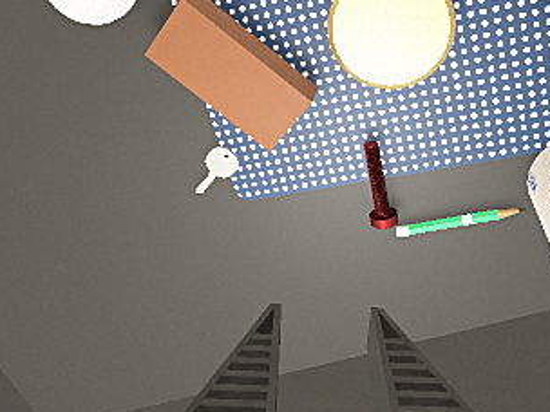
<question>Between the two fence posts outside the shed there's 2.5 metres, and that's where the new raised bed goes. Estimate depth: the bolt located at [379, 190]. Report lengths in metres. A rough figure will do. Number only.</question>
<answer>0.45</answer>
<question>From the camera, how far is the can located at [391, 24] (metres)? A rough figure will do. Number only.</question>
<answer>0.37</answer>
